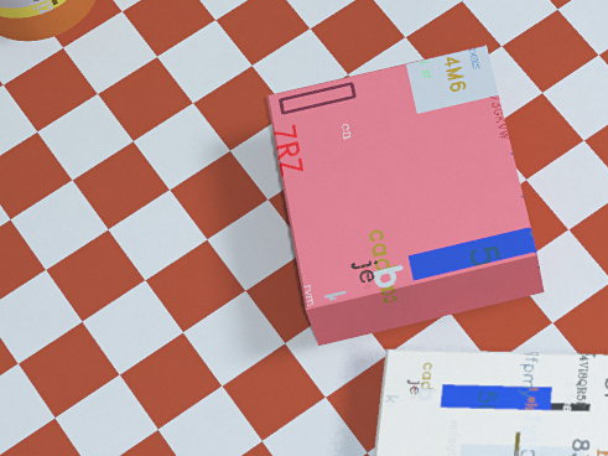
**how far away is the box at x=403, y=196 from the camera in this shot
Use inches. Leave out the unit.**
31.7

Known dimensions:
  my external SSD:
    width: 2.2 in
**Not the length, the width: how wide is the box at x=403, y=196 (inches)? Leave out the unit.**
2.9

